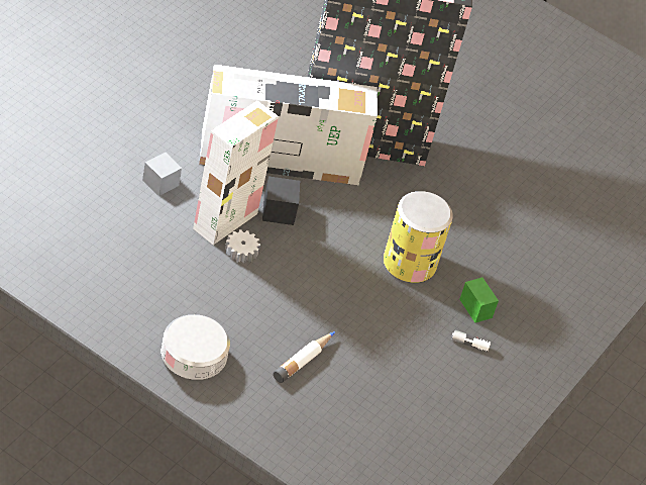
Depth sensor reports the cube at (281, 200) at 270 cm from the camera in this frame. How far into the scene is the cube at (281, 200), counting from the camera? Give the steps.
Distance from the camera ≈ 270.0 cm (as stated)
There's nothing to calculate: the depth is 270.0 cm.
